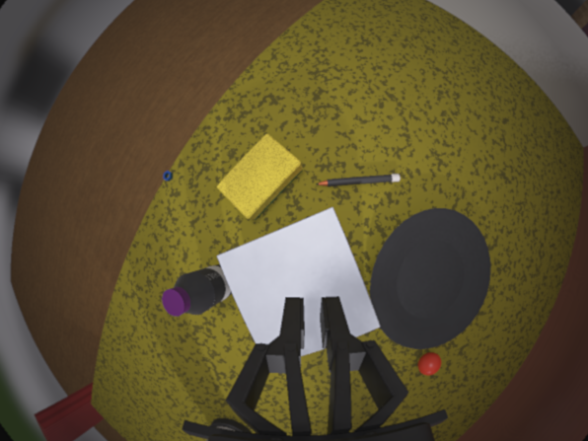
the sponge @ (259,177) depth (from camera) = 29.2 cm
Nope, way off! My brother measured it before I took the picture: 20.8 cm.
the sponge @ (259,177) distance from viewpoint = 20.8 cm
